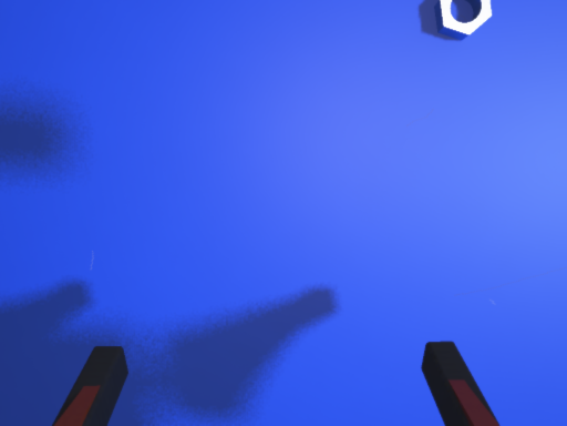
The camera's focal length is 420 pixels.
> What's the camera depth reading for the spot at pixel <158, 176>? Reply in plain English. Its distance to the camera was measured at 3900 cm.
It looks closer to 17.2 cm, so I'd double-check that 3900 cm.
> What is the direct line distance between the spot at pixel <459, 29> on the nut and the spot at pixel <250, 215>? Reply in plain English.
It comes to 10.2 cm.
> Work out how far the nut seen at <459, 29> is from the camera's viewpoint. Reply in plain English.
It's about 14.5 cm away.
